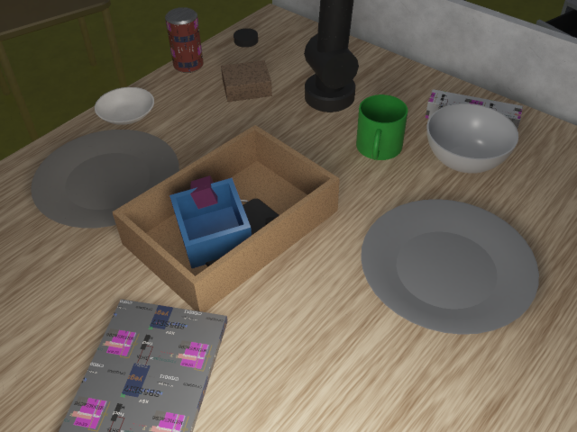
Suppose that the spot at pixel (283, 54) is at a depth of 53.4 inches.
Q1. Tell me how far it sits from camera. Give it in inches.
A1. 53.4

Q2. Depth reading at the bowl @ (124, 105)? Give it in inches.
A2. 48.4

